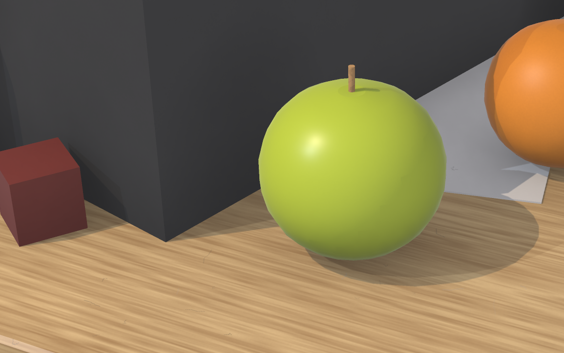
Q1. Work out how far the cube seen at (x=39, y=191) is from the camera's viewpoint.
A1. 50.4 cm

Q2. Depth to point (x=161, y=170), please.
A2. 49.5 cm

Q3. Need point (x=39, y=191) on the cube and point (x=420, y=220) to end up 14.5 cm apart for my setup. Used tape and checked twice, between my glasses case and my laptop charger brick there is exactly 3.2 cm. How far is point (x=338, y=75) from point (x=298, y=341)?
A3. 15 cm

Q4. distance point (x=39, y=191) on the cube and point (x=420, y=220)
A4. 15.2 cm

